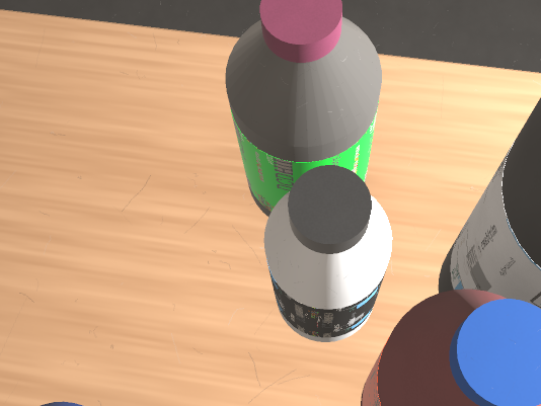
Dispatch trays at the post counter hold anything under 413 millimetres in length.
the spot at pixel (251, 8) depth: 1302 millimetres
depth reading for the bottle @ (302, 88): 300 millimetres
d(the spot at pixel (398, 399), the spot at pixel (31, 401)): 224 millimetres
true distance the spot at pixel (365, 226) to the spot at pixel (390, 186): 161 millimetres
